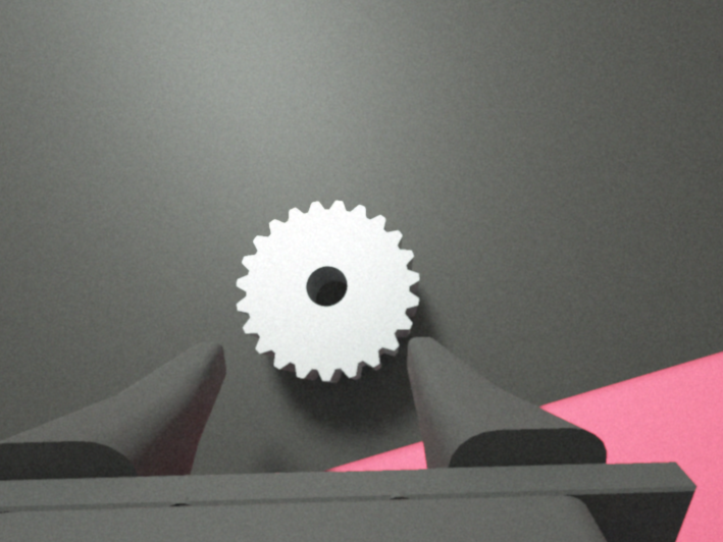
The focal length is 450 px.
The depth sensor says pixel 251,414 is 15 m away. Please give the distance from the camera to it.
I think there's been a mix-up: it looks like 15 centimetres, not 15 m.
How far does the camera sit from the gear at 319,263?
Depth: 14.2 centimetres.
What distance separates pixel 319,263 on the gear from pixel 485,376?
About 6.7 centimetres.
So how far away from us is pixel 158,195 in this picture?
It's 17.5 centimetres away.
